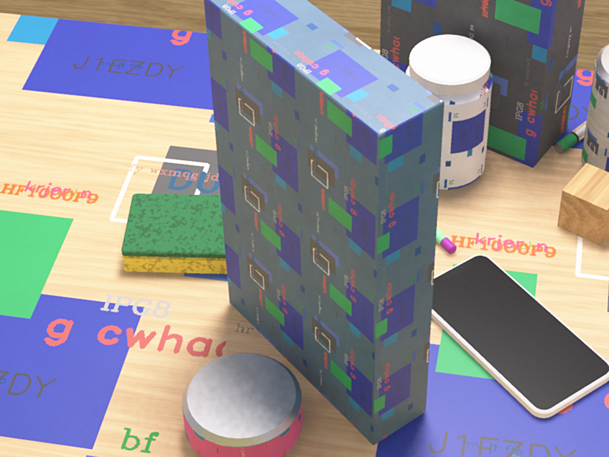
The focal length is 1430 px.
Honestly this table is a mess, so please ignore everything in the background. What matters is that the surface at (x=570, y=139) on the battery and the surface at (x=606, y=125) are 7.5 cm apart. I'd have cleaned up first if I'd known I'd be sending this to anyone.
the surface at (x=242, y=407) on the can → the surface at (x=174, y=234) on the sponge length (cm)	19.6
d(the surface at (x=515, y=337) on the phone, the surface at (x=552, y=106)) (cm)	23
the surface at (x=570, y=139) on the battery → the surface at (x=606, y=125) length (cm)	7.5
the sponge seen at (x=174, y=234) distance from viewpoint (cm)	114.7
